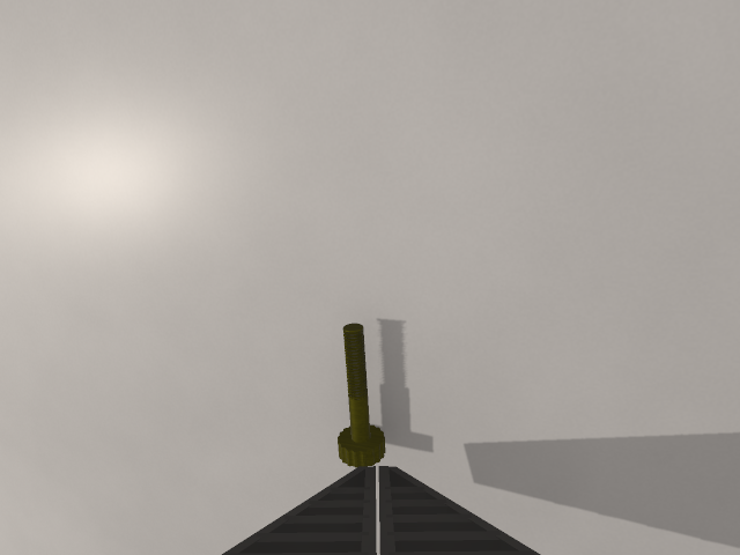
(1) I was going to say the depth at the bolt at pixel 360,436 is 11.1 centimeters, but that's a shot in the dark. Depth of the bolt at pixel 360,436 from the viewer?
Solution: 12.5 centimeters
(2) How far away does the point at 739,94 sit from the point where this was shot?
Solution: 8.5 centimeters
